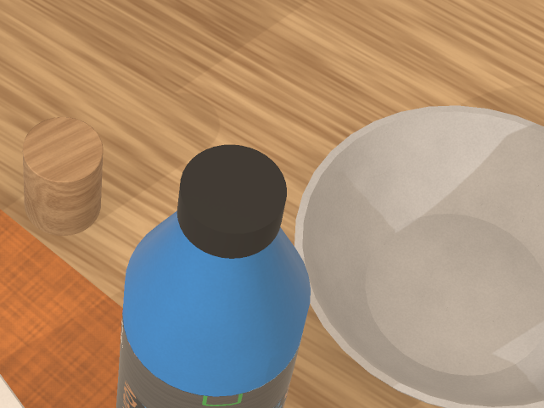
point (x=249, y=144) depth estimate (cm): 69.7
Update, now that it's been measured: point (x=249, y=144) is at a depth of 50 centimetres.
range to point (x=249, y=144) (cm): 50
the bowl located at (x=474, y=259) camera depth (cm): 48.3
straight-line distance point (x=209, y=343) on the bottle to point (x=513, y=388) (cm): 12.9
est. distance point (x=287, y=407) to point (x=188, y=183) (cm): 13.3
